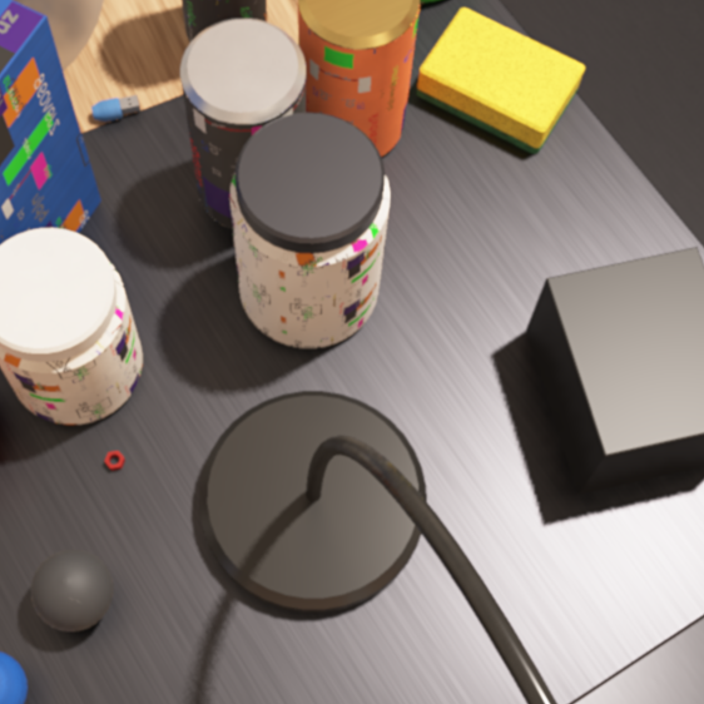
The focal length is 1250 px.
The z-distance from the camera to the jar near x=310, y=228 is 62 cm.
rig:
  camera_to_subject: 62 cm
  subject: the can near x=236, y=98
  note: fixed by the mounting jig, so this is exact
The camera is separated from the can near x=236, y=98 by 62 cm.
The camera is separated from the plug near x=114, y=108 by 74 cm.
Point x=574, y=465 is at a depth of 66.1 cm.
